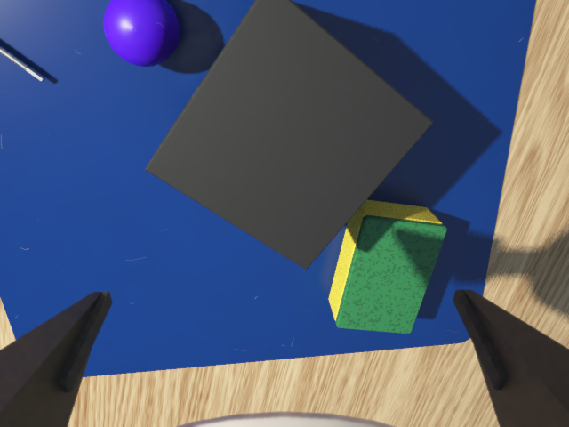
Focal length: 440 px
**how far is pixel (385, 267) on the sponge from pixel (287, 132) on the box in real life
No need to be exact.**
approx 14cm

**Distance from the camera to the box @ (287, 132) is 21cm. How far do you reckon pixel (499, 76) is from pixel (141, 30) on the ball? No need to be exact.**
Straight line: 23cm.

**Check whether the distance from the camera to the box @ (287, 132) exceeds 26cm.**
no

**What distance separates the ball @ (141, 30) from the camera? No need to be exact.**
It's 23cm away.

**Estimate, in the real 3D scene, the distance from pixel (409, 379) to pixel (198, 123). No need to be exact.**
I get 32cm.

